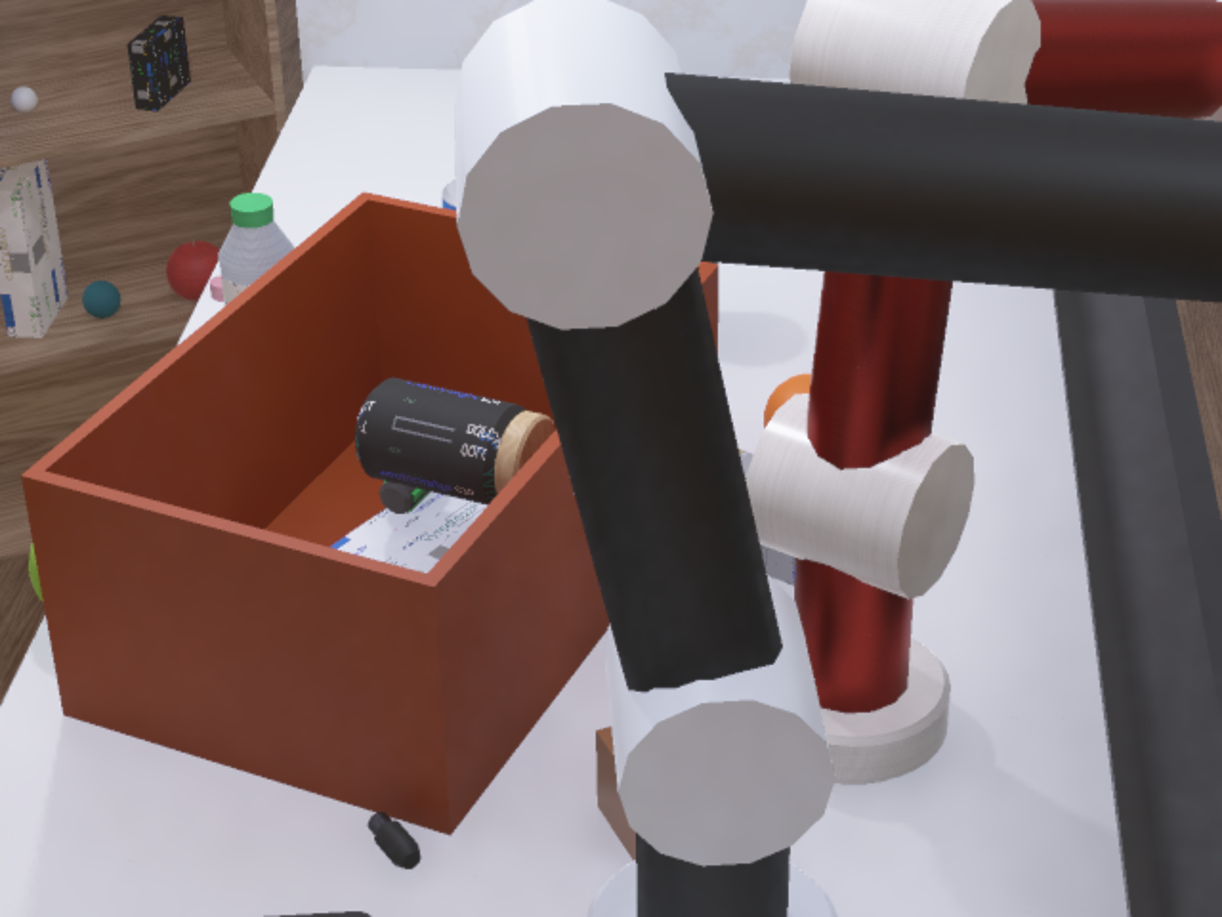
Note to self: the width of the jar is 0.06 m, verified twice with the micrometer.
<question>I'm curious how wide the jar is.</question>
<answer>0.06 m</answer>
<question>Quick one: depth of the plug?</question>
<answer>Depth: 1.28 m.</answer>
